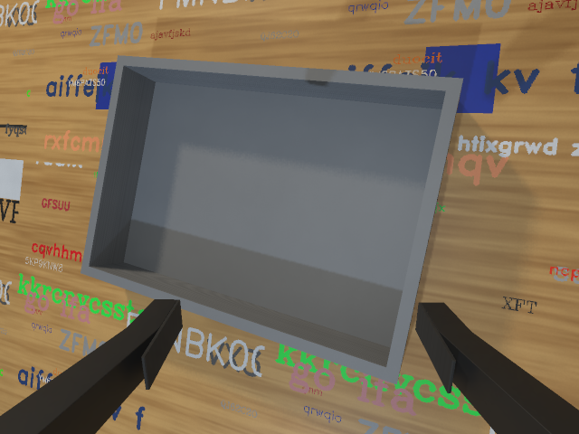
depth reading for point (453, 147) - 20.3 centimeters
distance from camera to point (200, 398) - 26.1 centimeters
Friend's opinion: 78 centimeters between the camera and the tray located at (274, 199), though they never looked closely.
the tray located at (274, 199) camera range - 24 centimeters
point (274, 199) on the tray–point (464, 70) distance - 13.3 centimeters
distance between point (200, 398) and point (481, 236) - 21.3 centimeters
